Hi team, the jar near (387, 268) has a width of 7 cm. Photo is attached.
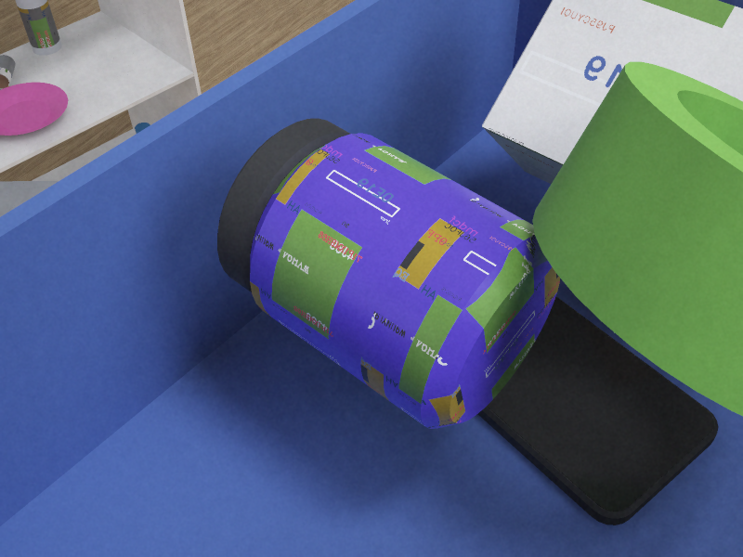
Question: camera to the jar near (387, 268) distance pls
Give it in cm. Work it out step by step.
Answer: Actual span = 7.0 cm (as stated)
Edges: (320, 351), (445, 176)
Span in the image = sqrt((445 - 320)**2 + (351 - 176)**2) = 215 px
Focal length ~ 870 px
Depth = focal length * actual span / span in the image = 870 * 7.0 / 215 = 28.3 cm
